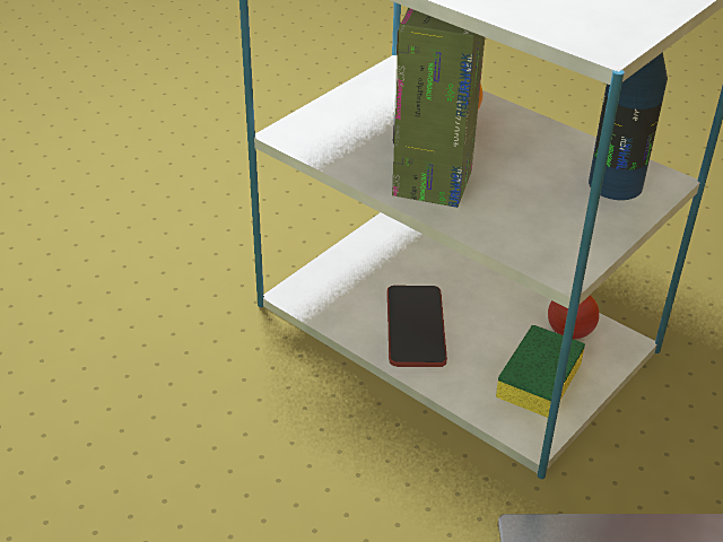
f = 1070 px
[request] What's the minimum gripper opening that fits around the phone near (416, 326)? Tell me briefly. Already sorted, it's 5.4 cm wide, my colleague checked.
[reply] 5.4 cm, as you mentioned.
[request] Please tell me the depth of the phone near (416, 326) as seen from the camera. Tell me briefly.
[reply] The depth is 104.3 cm.
